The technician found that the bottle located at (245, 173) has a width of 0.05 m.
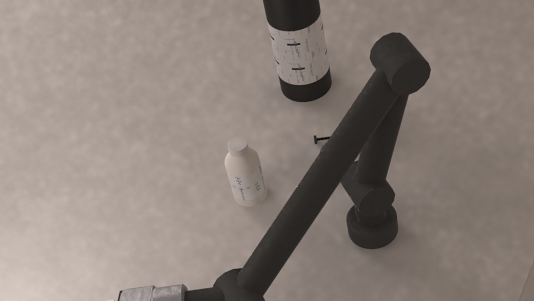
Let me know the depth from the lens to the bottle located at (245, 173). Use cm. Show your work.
Actual size ~ 5.0 cm (as stated)
Edge pixels: (228, 175), (261, 167)
Size in pixels = sqrt((261 - 228)**2 + (175 - 167)**2) = 34 px
Focal length ~ 1020 px
Depth = focal length * actual size / size in pixels = 1020 * 5.0 / 34 = 150.0 cm
